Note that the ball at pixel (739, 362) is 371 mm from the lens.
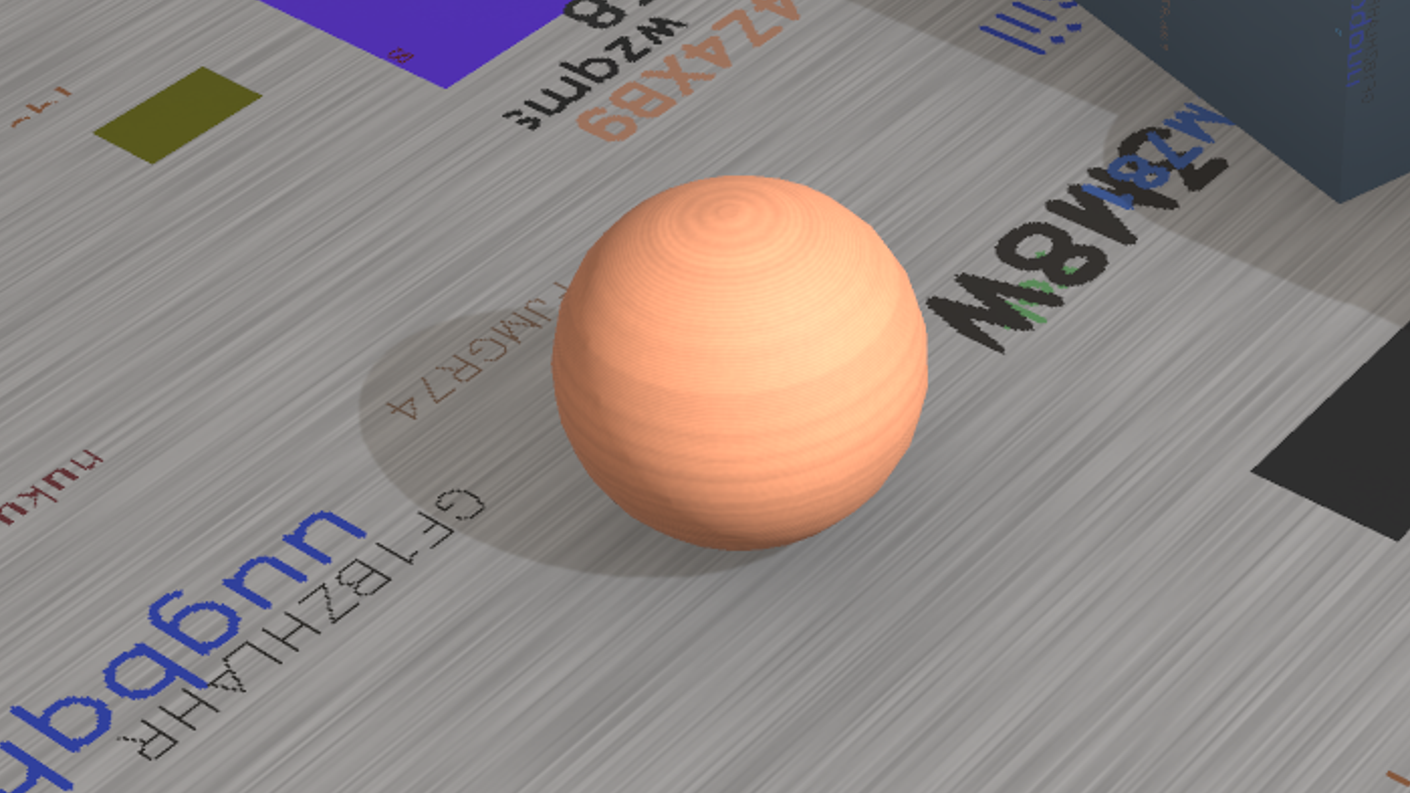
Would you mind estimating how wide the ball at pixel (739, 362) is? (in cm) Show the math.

Distance = 37.1 cm, as given
Edge pixels: (551, 363), (926, 363)
Size in pixels = 926 - 551 = 375 px
Focal length: about 3330 px
Real size = distance * size in pixels / focal length = 37.1 * 375 / 3330 = 4.2 cm
